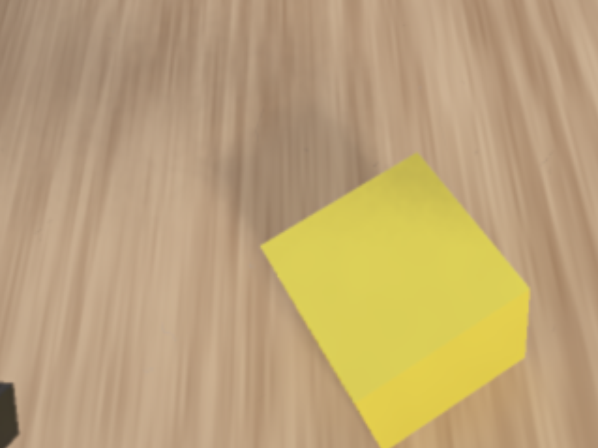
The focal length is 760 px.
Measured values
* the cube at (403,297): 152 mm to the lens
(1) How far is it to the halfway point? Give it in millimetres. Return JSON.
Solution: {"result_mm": 76}
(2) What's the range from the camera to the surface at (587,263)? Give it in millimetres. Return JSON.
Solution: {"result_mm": 188}
